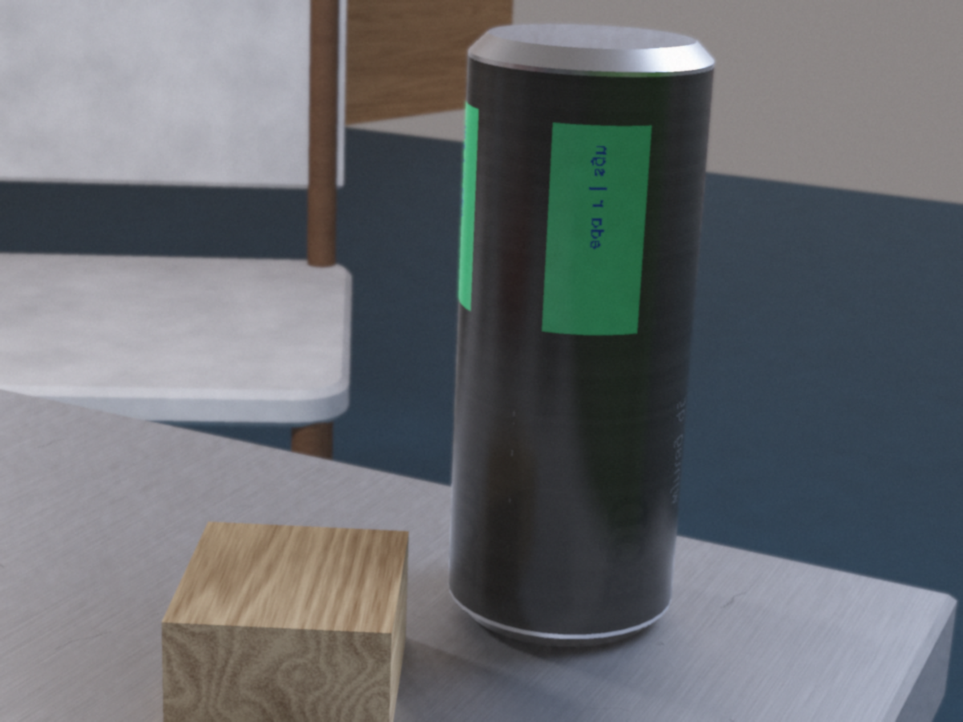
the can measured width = 5cm
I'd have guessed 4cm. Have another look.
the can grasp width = 5cm
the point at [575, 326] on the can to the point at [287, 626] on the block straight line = 9cm
